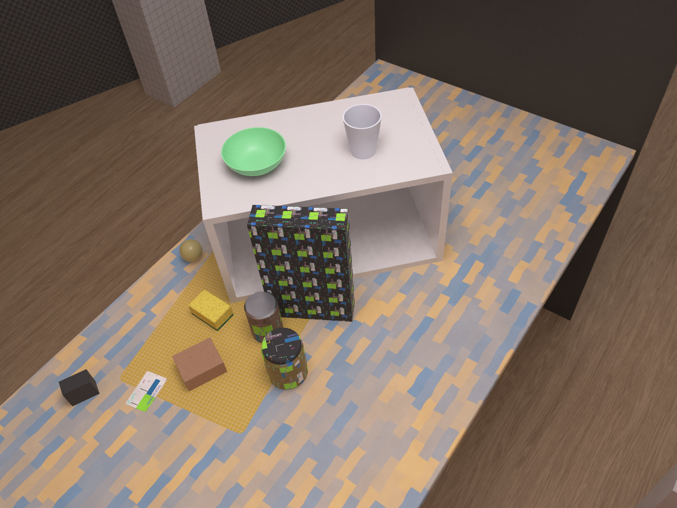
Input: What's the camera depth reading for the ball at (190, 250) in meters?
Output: 1.6 m.
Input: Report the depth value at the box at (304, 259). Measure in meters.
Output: 1.3 m.
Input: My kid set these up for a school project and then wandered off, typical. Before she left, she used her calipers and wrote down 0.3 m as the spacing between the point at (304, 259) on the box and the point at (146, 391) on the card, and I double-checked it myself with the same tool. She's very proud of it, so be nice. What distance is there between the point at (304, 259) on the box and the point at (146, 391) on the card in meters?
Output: 0.3 m.
